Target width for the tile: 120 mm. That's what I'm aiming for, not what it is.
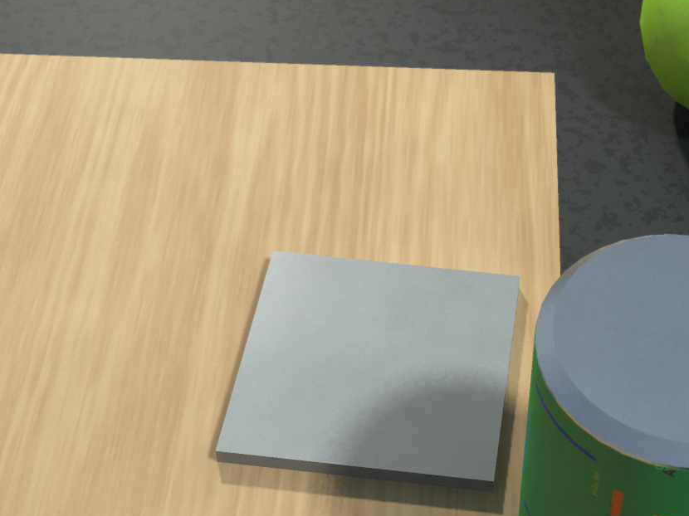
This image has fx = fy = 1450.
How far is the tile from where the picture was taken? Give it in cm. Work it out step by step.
True size ≈ 8.6 cm
Endpoints: (244, 355), (506, 384)
Apparent size = √((506 − 244)² + (384 − 355)²) = 264 px
Distance from the camera = focal length × true size ÷ apparent size = 1450 × 8.6 ÷ 264 = 47.2 cm
